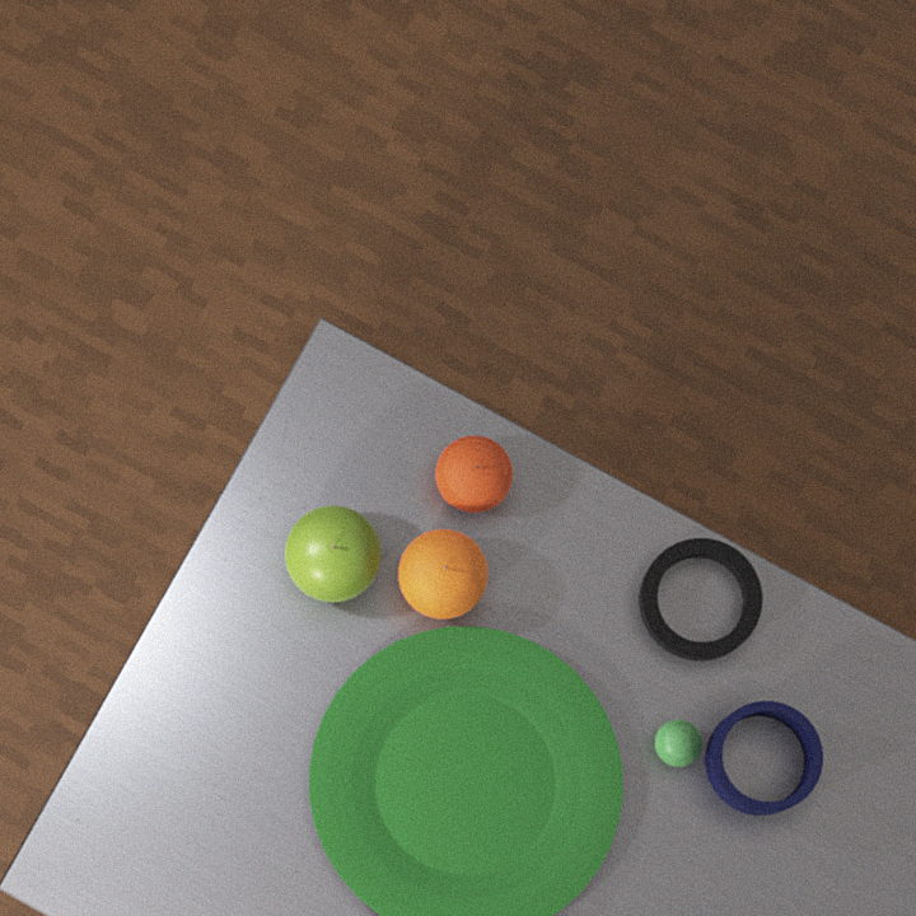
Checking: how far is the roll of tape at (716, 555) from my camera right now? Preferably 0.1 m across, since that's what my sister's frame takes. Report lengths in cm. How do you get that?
Physical size ≈ 10.5 cm
Edge pixels: (657, 643), (743, 556)
Size in pixels = √((743 - 657)² + (643 - 556)²) = 122 px
Focal length ≈ 3230 px
Distance from the camera = focal length · physical size / size in pixels = 3230 · 10.5 / 122 = 278.0 cm
